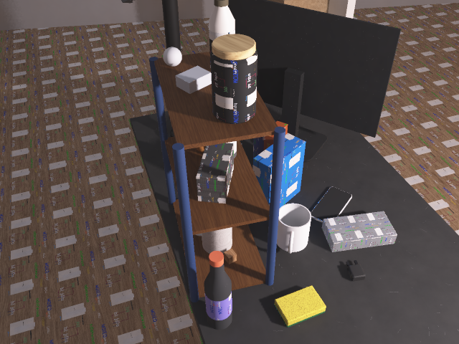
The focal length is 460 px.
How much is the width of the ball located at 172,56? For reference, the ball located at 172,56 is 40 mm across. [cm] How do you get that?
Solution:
Physical size: about 4.0 cm (given)
Answer: 4.0 cm
